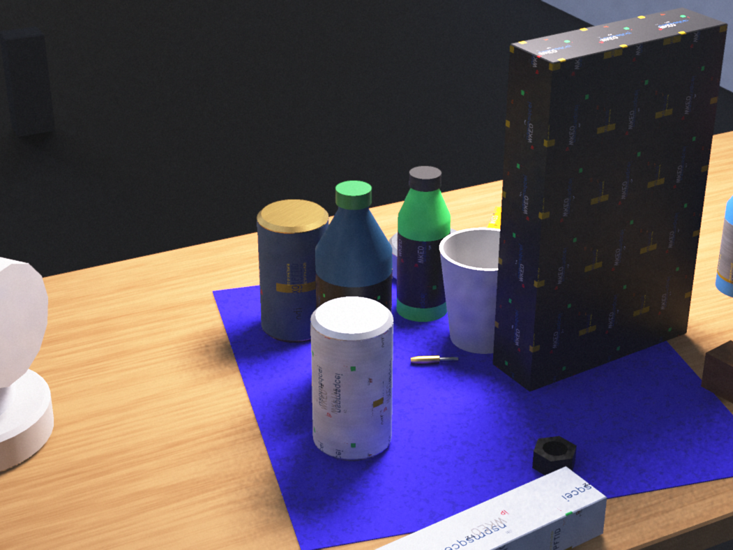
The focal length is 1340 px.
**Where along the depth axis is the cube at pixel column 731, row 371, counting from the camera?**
116.6cm.

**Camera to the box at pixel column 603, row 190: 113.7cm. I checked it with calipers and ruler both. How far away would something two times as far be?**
227.4cm.

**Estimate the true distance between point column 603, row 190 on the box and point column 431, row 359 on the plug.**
22.5cm.

